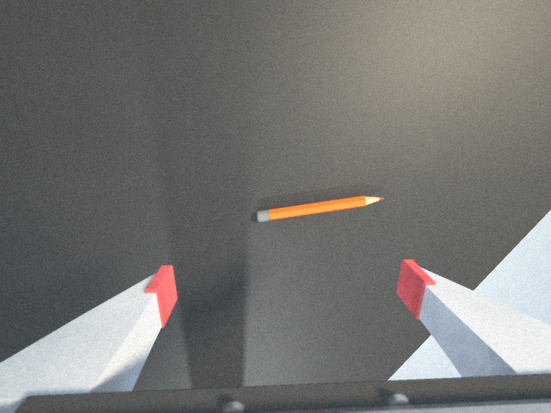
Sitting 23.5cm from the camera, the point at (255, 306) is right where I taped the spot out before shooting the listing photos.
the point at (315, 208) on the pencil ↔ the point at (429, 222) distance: 9.7cm
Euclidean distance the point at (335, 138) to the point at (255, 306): 15.9cm
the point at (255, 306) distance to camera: 23.5cm
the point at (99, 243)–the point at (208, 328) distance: 11.9cm
